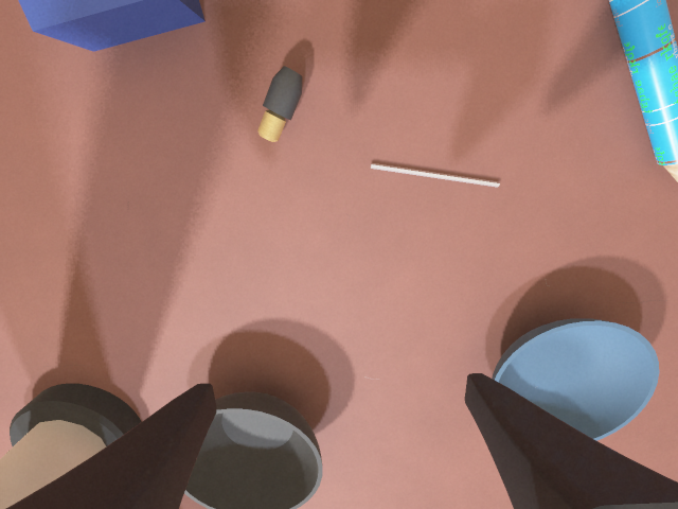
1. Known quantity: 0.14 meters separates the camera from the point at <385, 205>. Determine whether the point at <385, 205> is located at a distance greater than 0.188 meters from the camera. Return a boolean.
False
